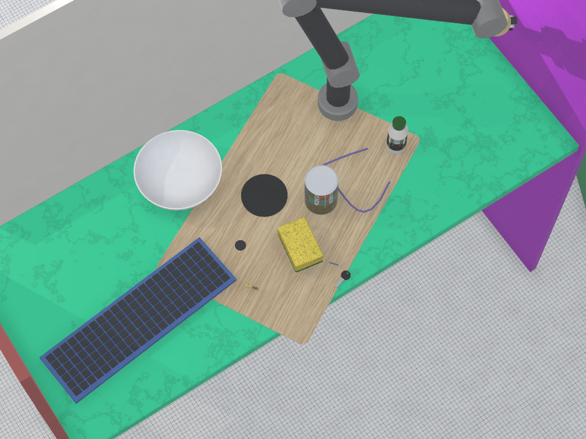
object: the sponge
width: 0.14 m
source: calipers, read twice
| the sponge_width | 0.14 m |
